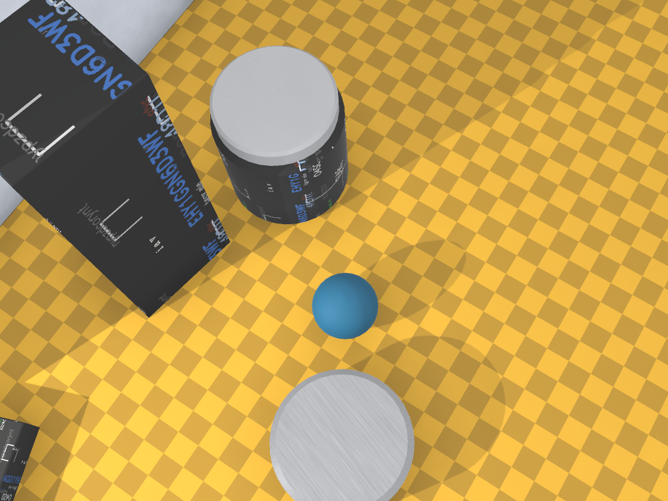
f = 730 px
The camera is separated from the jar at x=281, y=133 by 42.6cm.
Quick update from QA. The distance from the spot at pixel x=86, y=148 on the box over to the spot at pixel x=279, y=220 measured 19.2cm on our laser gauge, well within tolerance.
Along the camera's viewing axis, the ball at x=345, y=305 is 44.7cm out.
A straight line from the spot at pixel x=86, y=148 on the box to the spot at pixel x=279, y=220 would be 19.2cm long.
